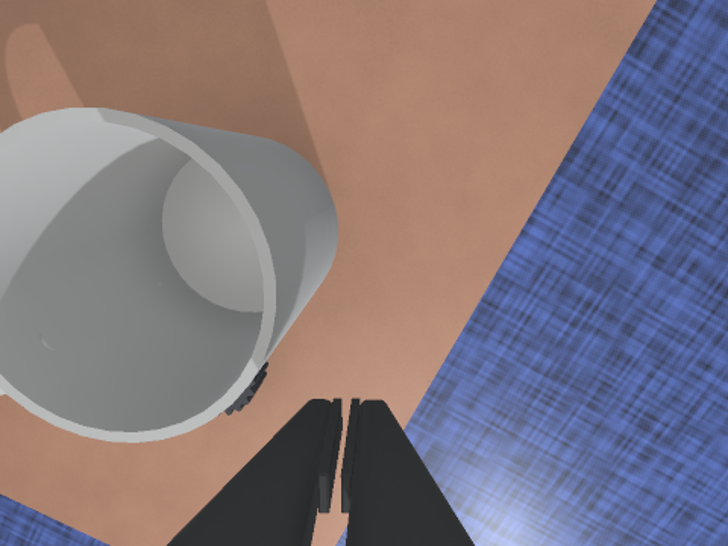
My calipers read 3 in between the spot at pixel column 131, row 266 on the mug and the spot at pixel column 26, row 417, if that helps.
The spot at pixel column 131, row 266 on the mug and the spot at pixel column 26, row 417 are 3 in apart.
